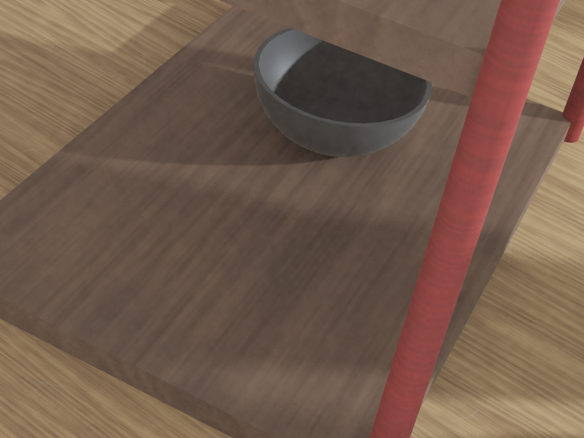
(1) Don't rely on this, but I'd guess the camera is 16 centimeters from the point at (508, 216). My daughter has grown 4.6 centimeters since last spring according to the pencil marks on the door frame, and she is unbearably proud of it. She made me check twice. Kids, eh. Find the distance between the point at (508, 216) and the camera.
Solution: Its depth is about 61.5 centimeters.
